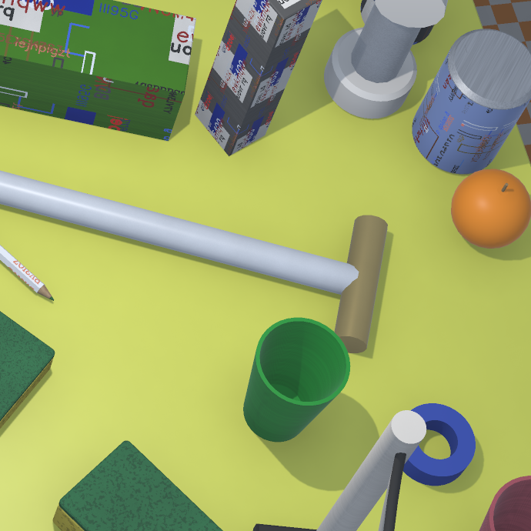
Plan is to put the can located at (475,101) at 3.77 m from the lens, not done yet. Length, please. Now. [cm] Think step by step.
Distance: about 171.5 cm
Edge pixels: (435, 165), (512, 36)
Span in the image = sqrt((512 - 435)^2 + (165 - 36)^2) = 150 px
Focal length: about 2150 px
True span = distance * span in the image / focal length = 171.5 * 150 / 2150 = 12.0 cm
